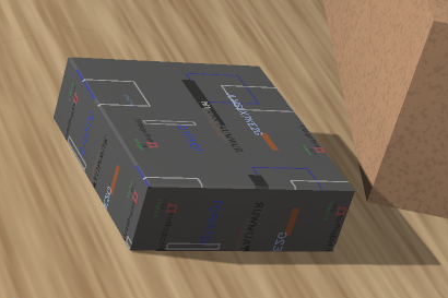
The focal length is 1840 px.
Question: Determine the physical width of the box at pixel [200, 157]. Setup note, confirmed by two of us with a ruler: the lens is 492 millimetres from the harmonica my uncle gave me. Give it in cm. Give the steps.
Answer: Distance ≈ 64.5 cm
Edges: (74, 152), (335, 165)
Size in pixels = √((335 - 74)² + (165 - 152)²) = 261 px
Physical size = distance · size in pixels / focal length = 64.5 · 261 / 1840 = 9.1 cm
